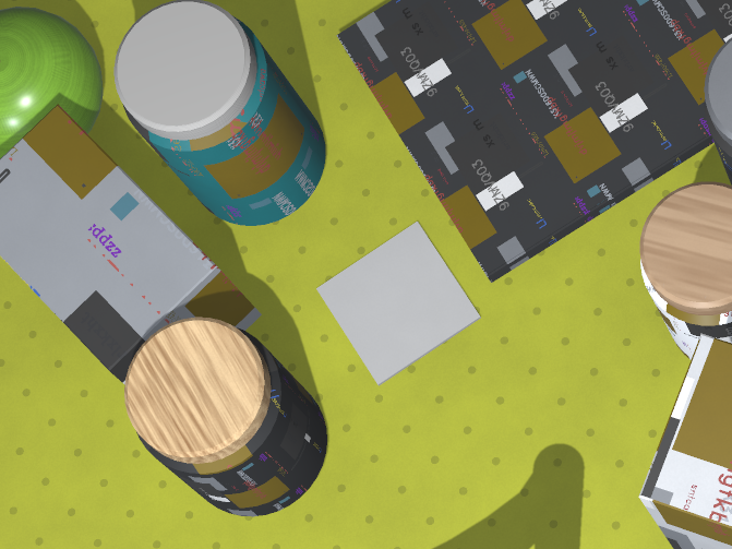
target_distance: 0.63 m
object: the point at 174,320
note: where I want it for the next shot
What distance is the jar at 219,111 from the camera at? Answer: 1.44 m
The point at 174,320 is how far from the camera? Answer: 1.48 m
